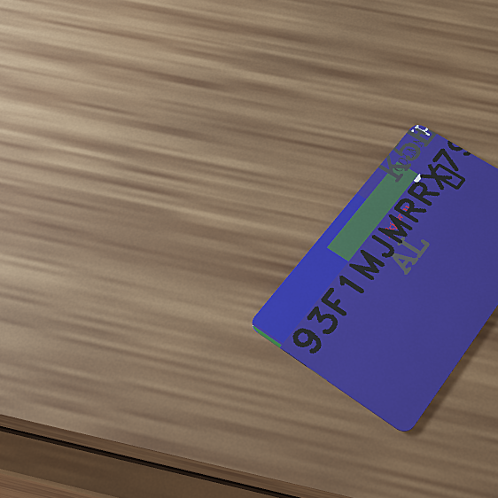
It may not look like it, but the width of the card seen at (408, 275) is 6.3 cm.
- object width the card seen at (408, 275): 6.3 cm.
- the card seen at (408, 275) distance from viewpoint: 30.8 cm.
